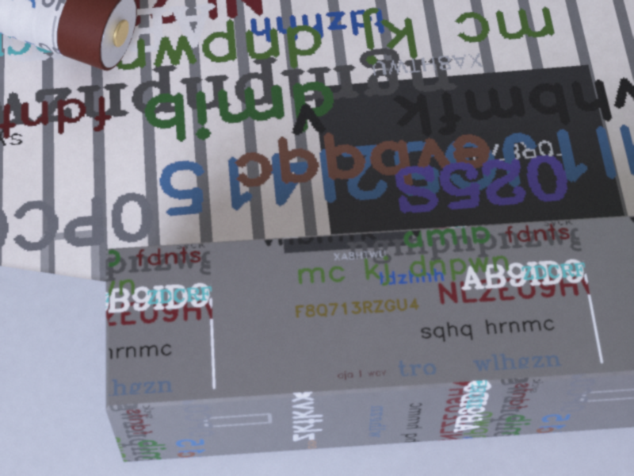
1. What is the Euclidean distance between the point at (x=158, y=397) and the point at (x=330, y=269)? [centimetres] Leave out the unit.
5.8
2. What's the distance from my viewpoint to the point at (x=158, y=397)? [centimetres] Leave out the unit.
35.6
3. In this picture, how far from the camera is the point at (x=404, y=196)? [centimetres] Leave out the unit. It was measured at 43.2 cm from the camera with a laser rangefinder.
43.2
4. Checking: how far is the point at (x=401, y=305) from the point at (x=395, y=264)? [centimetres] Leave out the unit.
1.2
